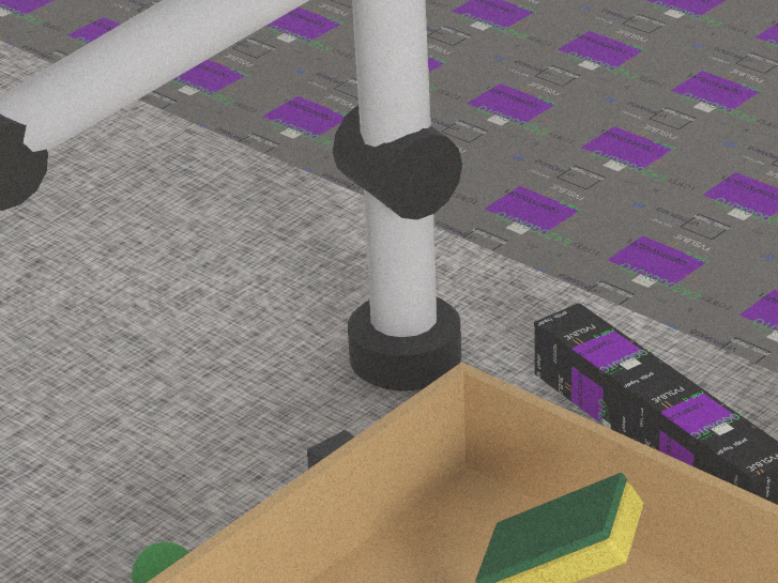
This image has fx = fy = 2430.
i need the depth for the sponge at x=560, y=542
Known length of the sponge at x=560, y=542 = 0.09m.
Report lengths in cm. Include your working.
Physical span = 9.0 cm (given)
Edge pixels: (478, 575), (640, 511)
Span in pixels = √((640 − 478)² + (575 − 511)²) = 174 px
Distance = focal length × physical span / span in pixels = 2430 × 9.0 / 174 = 125.7 cm
